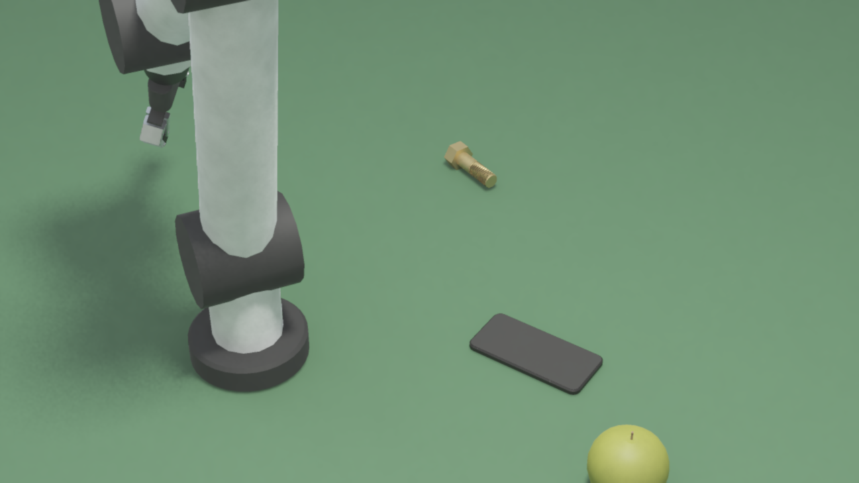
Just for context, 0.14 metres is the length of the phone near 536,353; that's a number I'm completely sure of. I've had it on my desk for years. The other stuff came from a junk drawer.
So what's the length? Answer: 0.14 metres.
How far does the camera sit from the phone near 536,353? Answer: 1.54 metres.
